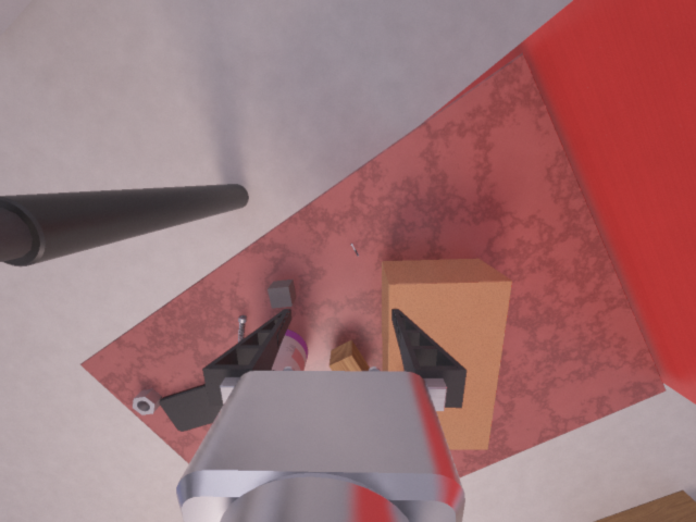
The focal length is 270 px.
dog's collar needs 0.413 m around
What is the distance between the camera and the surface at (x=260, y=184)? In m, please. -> 0.99 m
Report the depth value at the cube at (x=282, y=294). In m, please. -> 0.347 m
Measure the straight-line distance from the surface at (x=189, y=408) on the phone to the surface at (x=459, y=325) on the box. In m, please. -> 0.424 m
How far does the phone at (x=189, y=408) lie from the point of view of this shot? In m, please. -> 0.429 m
